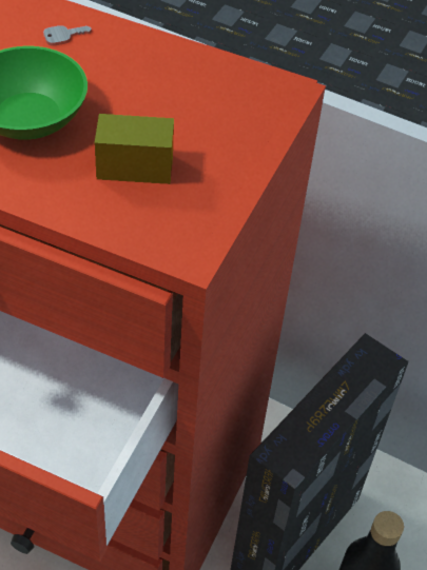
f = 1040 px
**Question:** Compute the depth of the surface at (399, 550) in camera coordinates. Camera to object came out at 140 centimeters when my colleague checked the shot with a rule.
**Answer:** You said it's 140 centimeters.

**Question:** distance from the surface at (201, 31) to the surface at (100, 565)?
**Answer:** I get 270.3 centimeters.

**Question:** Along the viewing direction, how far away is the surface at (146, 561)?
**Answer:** Depth: 123.5 centimeters.

